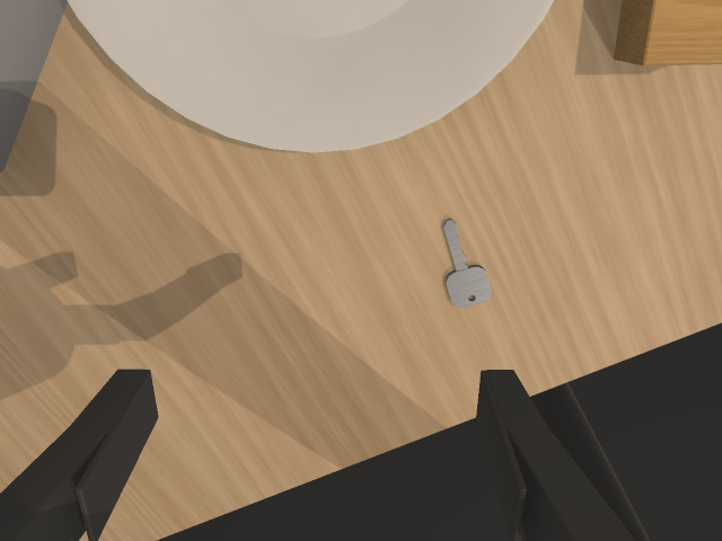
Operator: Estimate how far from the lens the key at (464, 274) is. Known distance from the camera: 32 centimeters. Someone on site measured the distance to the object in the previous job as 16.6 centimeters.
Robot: 32 centimeters
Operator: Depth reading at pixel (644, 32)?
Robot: 24.4 centimeters
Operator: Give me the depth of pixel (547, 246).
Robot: 31.6 centimeters
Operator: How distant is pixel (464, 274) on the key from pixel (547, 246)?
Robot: 4.7 centimeters
